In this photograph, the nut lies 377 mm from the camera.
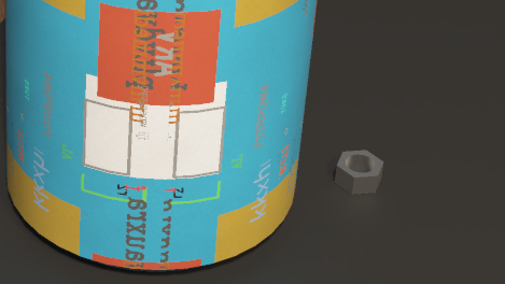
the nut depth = 377 mm
